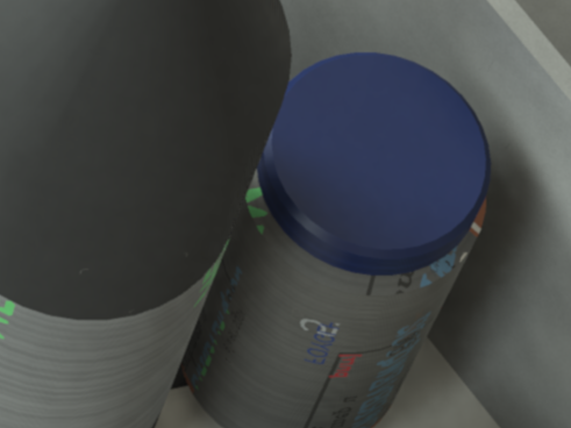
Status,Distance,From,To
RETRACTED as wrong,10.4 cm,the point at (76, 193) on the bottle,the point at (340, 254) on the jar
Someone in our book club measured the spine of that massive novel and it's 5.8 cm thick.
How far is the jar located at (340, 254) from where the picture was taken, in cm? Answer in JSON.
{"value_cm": 117.6}
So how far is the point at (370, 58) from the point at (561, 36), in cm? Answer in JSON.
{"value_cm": 19.1}
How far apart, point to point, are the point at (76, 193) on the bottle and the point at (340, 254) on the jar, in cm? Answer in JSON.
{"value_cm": 13}
